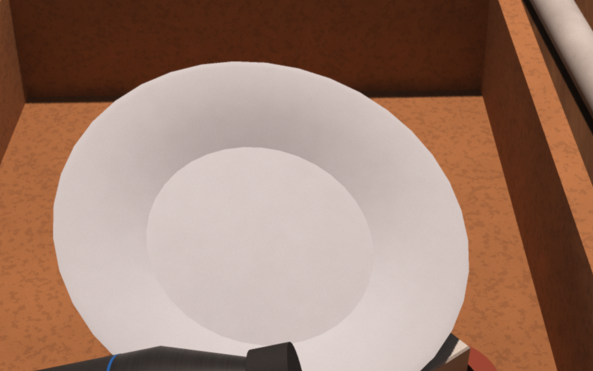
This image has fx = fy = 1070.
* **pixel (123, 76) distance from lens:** 64 cm
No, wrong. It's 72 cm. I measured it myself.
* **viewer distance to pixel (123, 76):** 72 cm
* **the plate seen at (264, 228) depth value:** 47 cm
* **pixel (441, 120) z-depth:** 69 cm
